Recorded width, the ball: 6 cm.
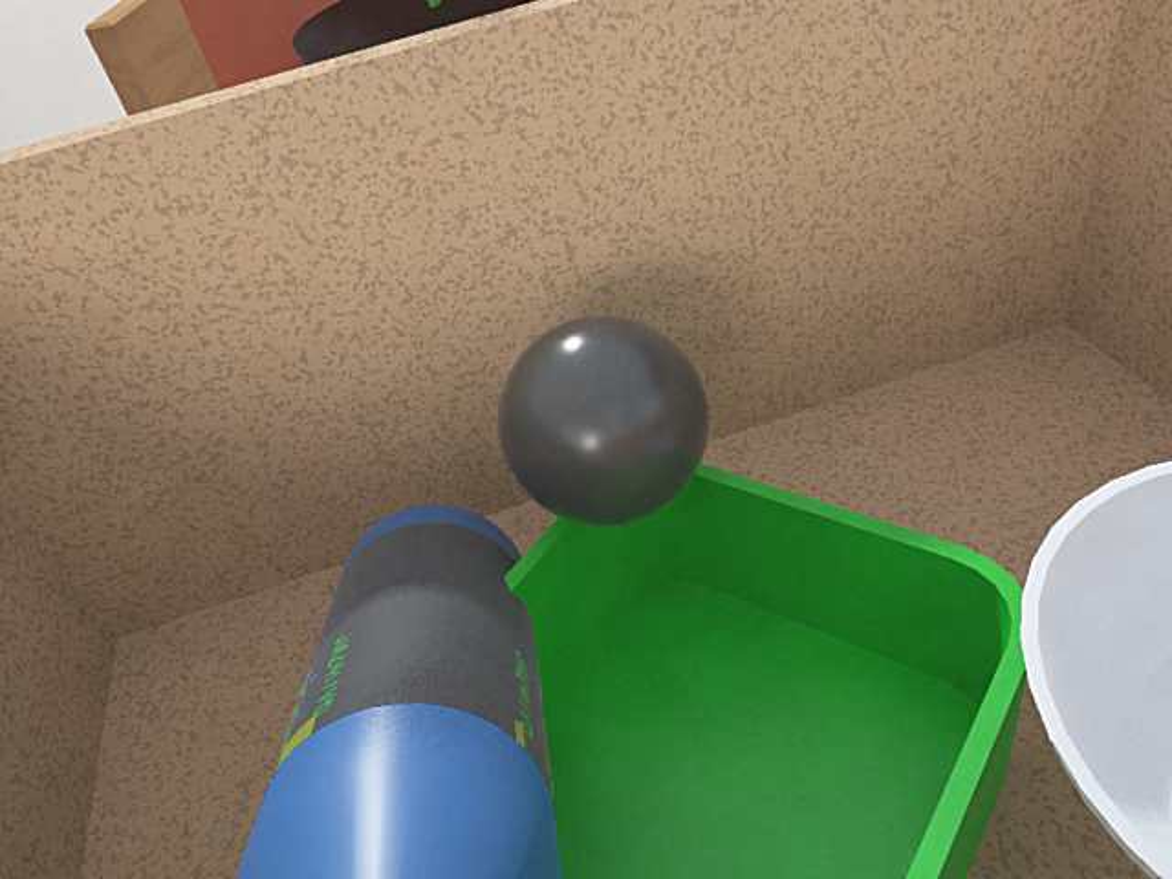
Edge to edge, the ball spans 6 cm.
